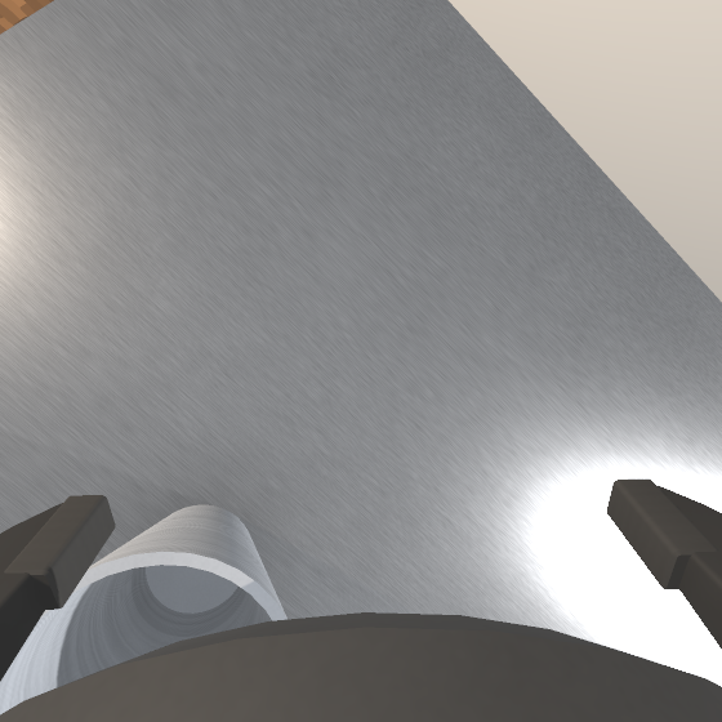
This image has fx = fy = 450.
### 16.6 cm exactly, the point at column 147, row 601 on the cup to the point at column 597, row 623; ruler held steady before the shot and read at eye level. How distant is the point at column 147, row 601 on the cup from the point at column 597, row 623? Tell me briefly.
16.6 cm, as you mentioned.

